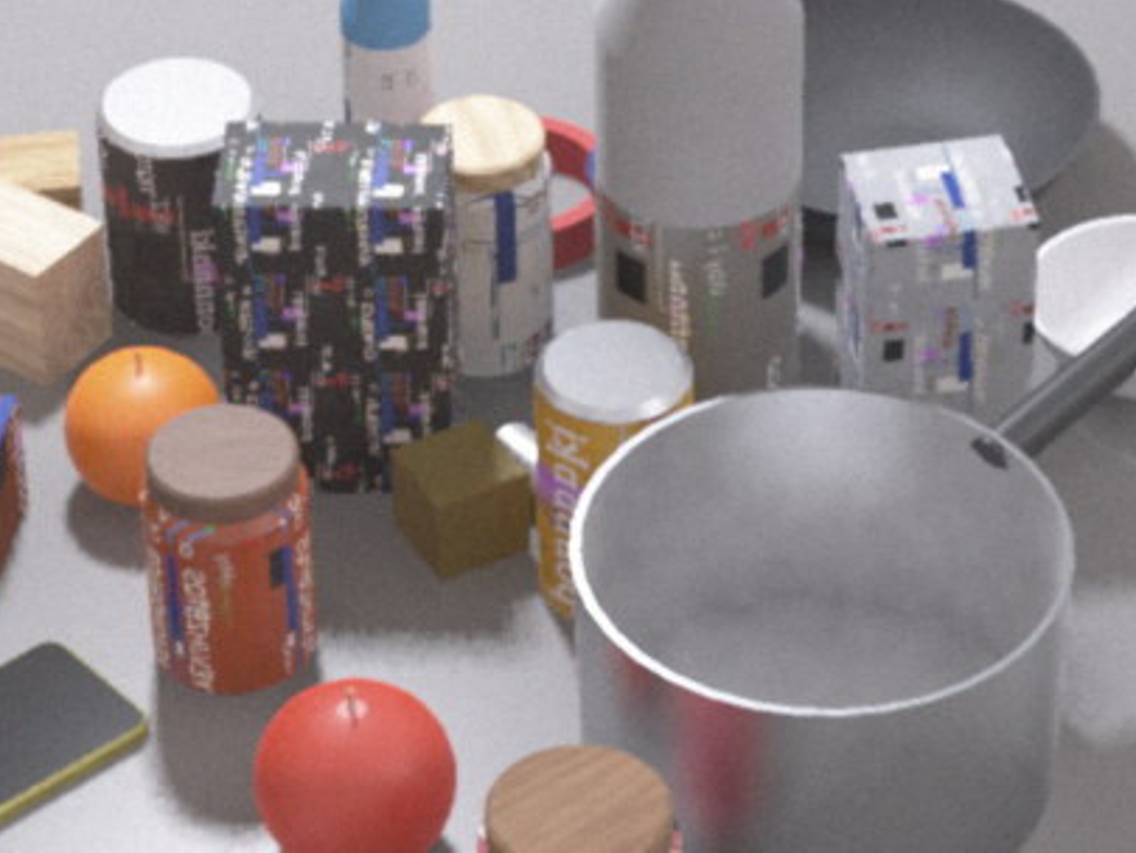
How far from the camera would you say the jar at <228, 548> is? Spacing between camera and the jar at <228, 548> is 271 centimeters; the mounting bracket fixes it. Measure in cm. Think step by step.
Depth = 271.0 cm (your figure)
There's nothing to calculate: the depth is 271.0 cm.
